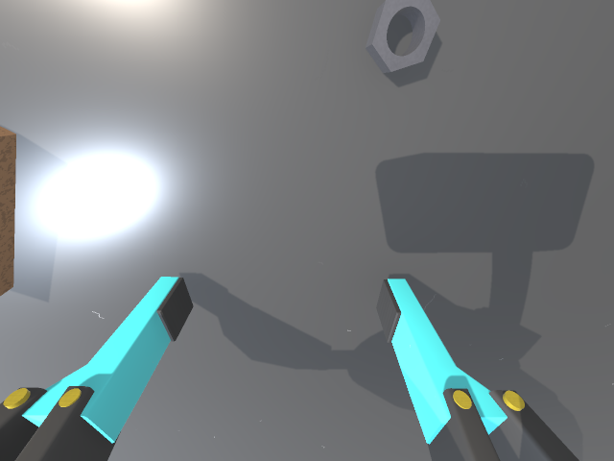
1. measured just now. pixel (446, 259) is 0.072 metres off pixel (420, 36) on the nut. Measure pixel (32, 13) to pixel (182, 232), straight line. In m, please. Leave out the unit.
0.058
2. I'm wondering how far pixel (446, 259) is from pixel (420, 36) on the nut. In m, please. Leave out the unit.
0.072
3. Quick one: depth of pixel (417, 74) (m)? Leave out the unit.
0.056
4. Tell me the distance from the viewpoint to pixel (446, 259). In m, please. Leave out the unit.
0.088
